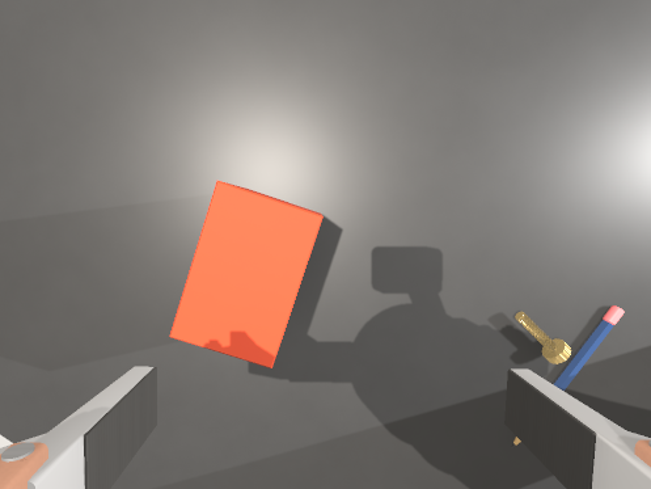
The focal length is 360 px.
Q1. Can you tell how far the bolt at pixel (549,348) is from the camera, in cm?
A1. 27.6 cm

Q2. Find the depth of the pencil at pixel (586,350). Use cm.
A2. 28.3 cm

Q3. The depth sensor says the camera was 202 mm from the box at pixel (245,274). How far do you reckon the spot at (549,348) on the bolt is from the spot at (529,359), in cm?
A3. 2.3 cm

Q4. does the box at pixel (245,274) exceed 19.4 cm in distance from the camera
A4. yes

